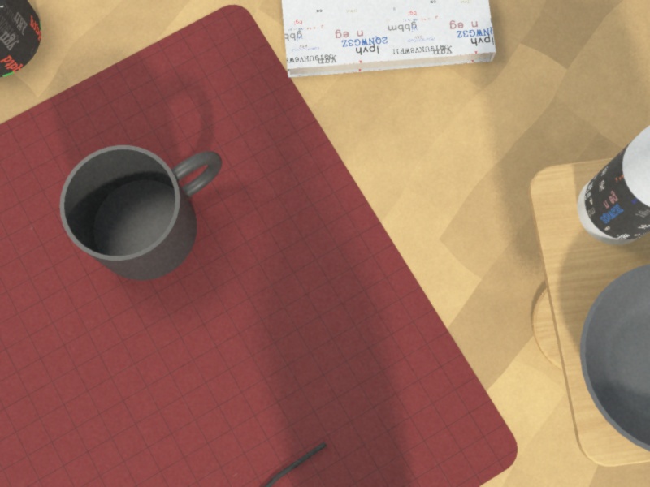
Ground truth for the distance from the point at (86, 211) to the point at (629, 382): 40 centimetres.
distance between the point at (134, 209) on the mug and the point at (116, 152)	7 centimetres.
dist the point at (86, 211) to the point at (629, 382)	40 centimetres.
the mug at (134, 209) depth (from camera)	63.2 centimetres.
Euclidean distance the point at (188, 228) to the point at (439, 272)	19.7 centimetres.
